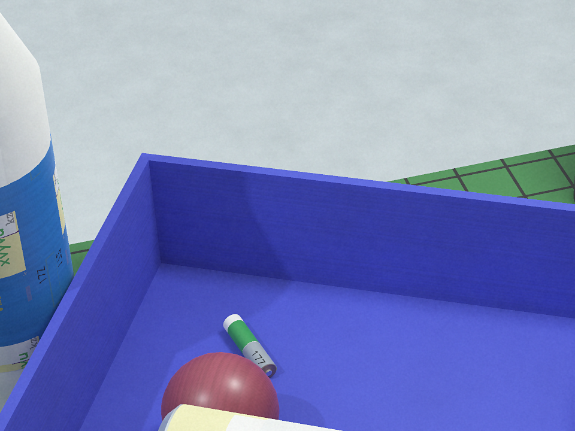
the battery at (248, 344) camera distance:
0.852 meters.
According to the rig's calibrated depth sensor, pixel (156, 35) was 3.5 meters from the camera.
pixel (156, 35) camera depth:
3.5 meters.
